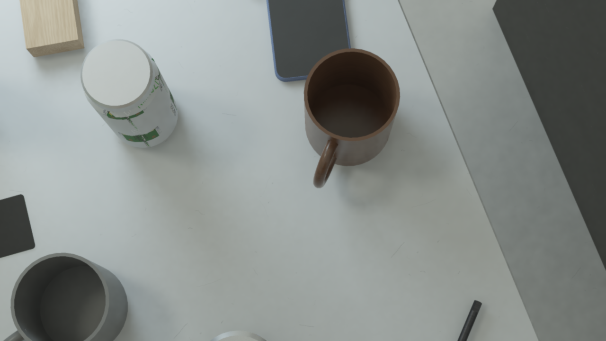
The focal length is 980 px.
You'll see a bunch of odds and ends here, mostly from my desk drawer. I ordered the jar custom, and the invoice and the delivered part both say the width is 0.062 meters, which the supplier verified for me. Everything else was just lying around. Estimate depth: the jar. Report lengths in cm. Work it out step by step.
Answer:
Real span = 6.2 cm (as stated)
Edge pixels: (96, 110), (162, 76)
Span in the image = sqrt((162 - 96)^2 + (110 - 76)^2) = 74 px
Distance from the camera = focal length * real span / span in the image = 980 * 6.2 / 74 = 82.1 cm
